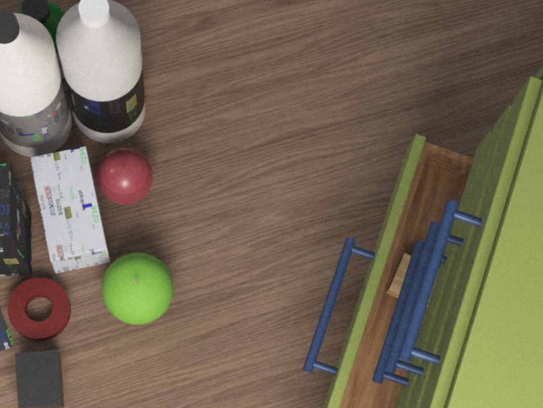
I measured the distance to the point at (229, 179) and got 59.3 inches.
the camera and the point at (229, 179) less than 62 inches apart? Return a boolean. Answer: true
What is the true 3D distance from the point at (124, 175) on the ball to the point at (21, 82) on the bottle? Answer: 7.7 inches
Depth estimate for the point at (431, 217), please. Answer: 55.6 inches
